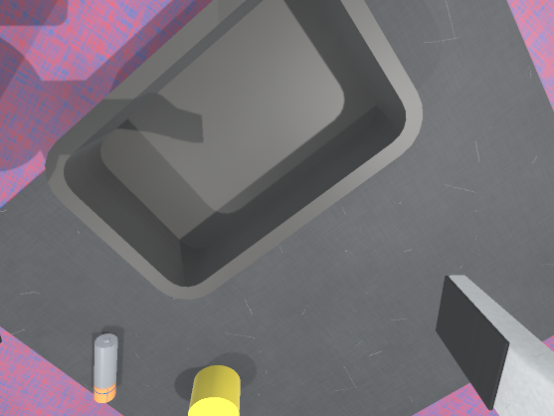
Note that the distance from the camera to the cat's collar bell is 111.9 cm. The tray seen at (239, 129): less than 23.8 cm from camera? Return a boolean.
true

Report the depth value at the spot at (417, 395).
29.5 cm

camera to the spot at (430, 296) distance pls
26 cm

